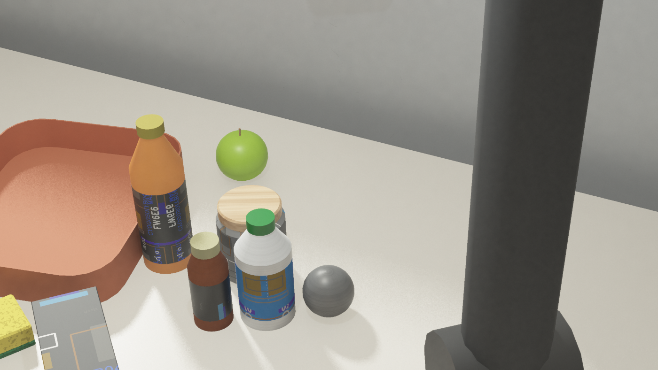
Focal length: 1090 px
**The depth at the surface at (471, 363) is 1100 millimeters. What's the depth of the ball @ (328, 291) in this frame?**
~1368 millimeters

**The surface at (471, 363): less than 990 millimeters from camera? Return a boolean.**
false

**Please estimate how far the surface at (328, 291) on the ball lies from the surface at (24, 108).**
~753 millimeters

